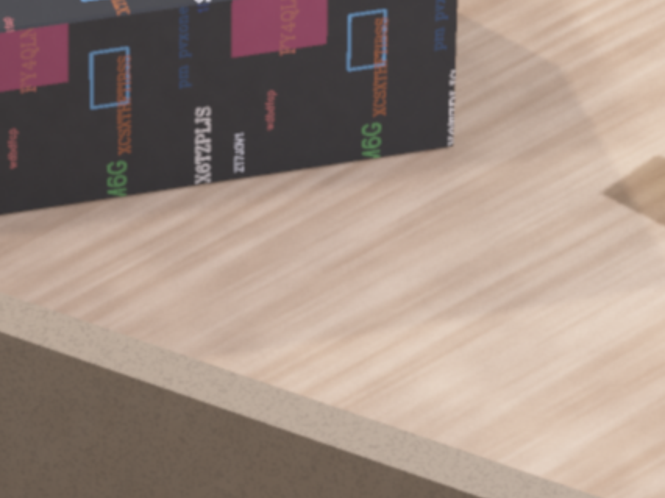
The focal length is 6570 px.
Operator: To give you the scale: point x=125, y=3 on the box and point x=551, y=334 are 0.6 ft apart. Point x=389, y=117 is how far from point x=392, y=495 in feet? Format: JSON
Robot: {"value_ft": 1.3}
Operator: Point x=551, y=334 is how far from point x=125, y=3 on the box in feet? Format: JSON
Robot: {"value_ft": 0.6}
